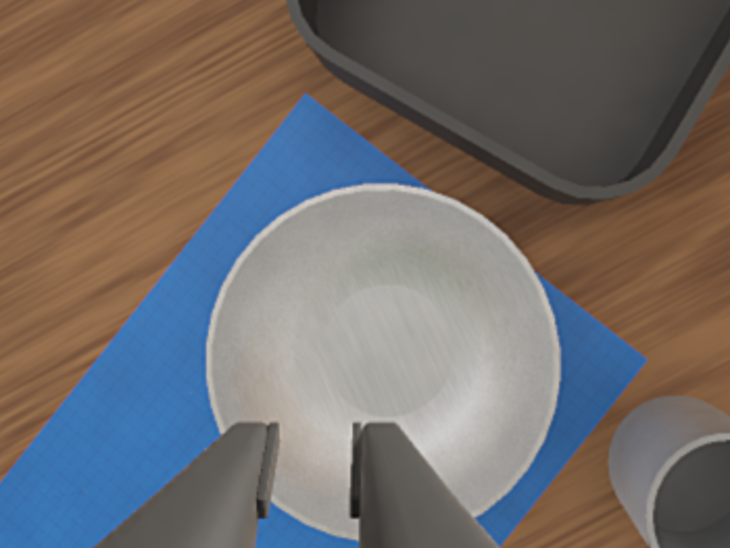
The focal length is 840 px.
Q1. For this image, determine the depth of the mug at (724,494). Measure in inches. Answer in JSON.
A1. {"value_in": 18.3}

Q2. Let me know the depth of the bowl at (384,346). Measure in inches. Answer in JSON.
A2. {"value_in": 19}

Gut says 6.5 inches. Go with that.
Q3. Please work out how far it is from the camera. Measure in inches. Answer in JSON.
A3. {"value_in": 19}

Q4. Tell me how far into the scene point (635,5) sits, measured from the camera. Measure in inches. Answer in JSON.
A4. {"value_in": 18.2}

